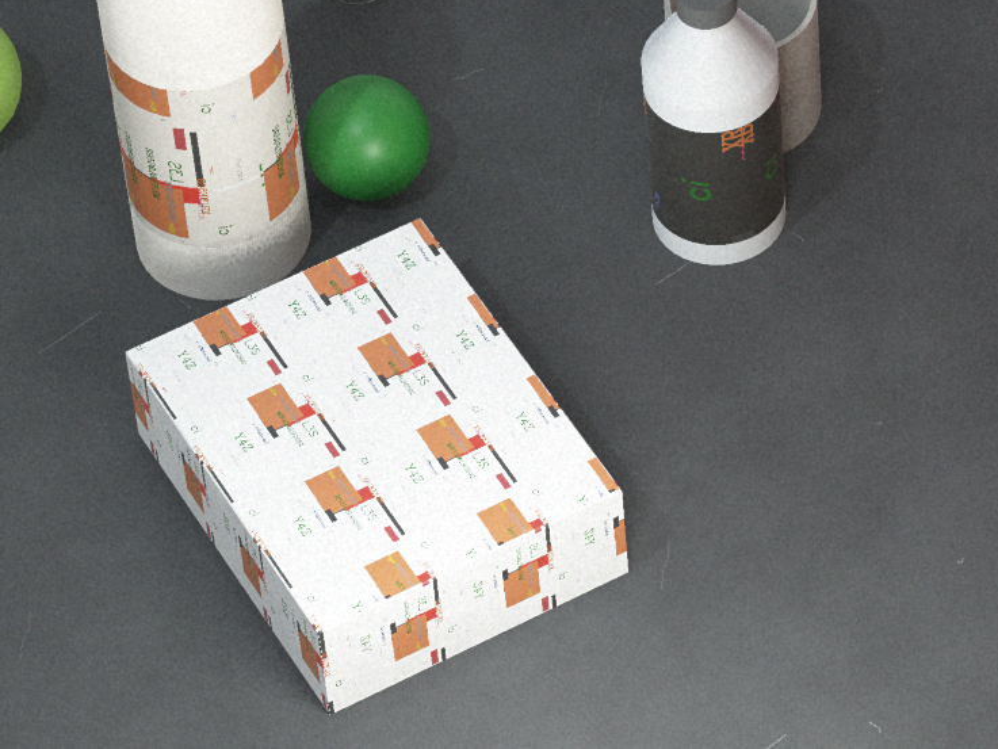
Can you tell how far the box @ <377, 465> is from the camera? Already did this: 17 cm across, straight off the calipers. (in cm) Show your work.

True size ≈ 17.0 cm (your figure)
Edge pixels: (228, 562), (525, 361)
Size in the image = √((525 − 228)² + (562 − 361)²) = 359 px
Focal length ≈ 6610 px
Distance = focal length × true size / size in the image = 6610 × 17.0 / 359 = 313.0 cm
